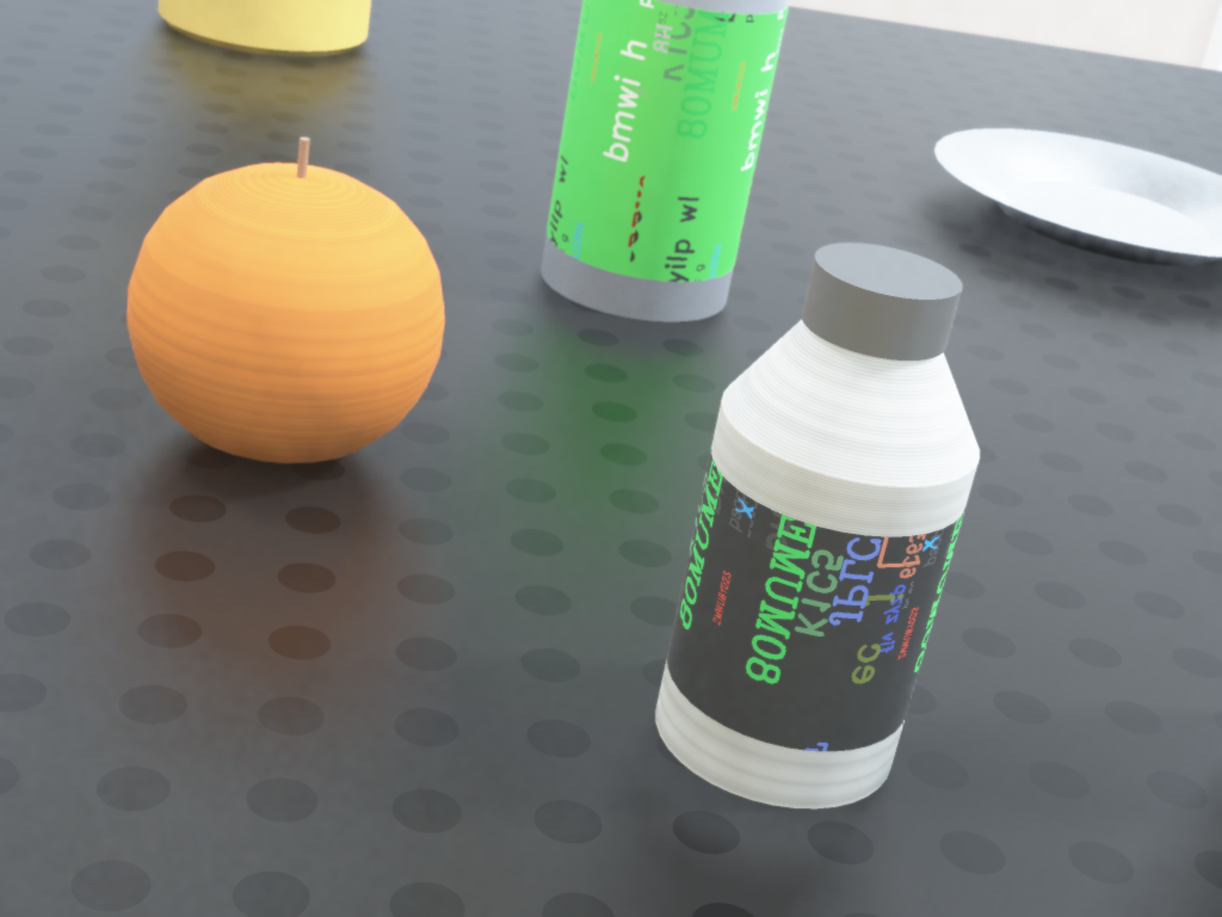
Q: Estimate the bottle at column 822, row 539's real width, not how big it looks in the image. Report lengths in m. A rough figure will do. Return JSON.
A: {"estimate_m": 0.05}
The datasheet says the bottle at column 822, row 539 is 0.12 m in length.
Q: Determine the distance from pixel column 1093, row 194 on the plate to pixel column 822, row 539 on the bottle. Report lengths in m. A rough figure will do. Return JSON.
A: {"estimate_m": 0.55}
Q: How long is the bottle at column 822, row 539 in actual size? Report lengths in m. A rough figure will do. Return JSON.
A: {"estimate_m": 0.12}
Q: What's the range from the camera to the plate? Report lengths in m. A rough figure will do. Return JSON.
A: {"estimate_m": 0.86}
